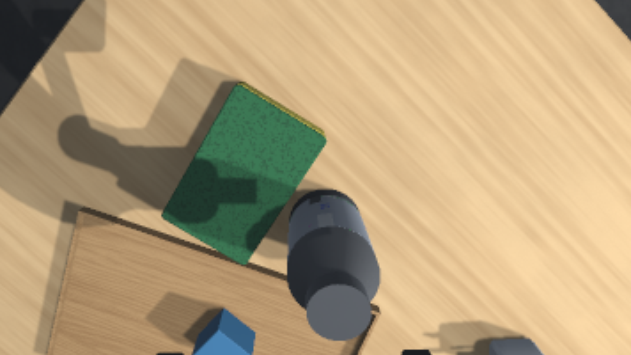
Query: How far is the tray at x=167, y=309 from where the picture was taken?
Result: About 36.2 centimetres.
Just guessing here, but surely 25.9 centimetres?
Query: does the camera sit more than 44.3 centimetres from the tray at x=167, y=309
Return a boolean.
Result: False
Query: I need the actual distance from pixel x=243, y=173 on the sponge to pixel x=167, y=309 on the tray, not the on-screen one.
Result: Close to 13.4 centimetres.
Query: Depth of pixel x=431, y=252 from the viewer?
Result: The camera is 36.1 centimetres from pixel x=431, y=252.
